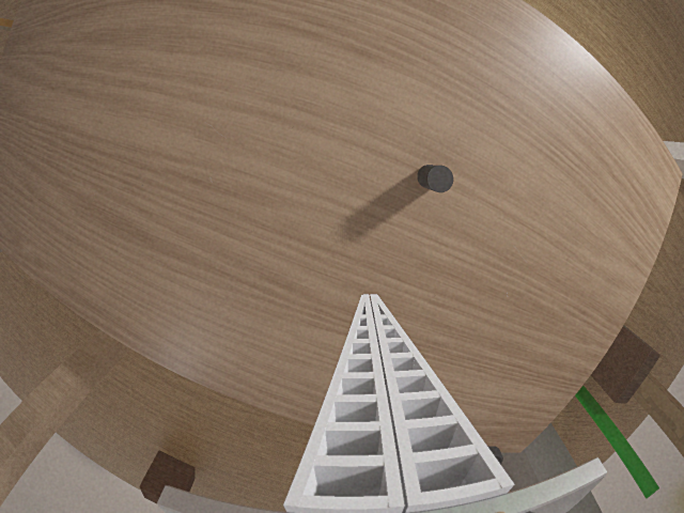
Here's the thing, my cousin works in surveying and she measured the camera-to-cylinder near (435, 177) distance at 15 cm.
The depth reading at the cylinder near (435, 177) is 15 cm.
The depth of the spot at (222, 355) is 22.4 cm.
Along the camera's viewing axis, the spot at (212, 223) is 18.7 cm out.
